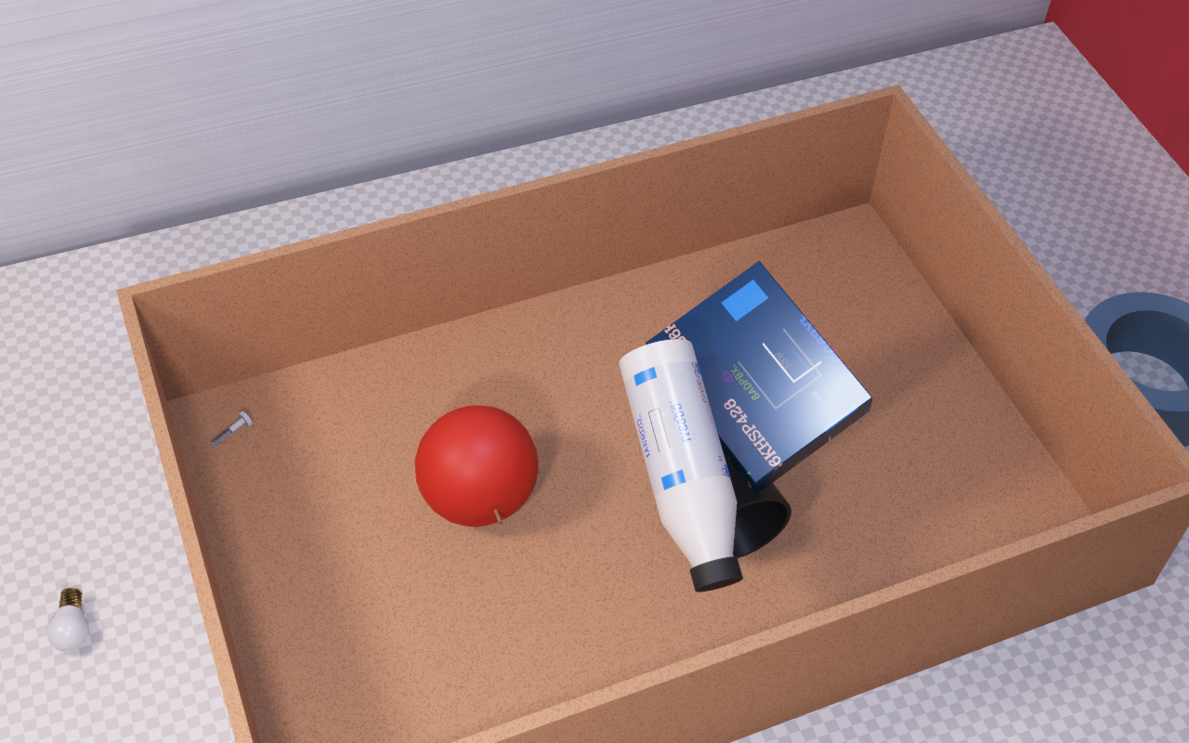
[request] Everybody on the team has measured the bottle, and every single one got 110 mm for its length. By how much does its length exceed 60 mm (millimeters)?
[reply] 50 mm
